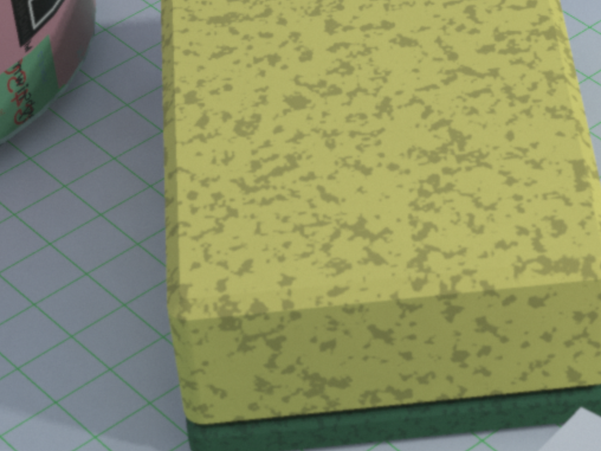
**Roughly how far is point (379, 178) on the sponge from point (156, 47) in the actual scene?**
3.5 inches

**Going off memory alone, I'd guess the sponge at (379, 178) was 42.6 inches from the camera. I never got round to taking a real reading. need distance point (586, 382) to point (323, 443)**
approx 1.5 inches

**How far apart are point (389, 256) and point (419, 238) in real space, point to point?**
Roughly 0.2 inches.

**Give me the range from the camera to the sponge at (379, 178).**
Depth: 14.1 inches.

